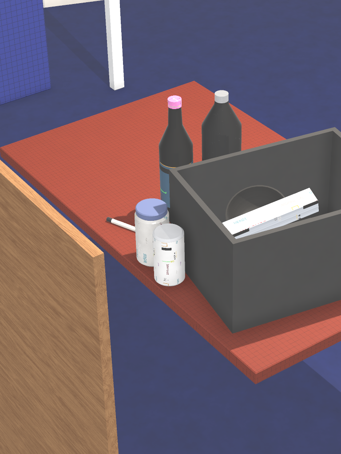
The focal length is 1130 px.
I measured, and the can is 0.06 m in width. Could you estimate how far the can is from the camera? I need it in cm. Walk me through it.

Real span = 6.0 cm (your figure)
Opposite edges: (153, 255), (184, 254)
Span in the image = sqrt((184 - 153)^2 + (255 - 254)^2) = 31 px
Depth = focal length * real span / span in the image = 1130 * 6.0 / 31 = 218.7 cm
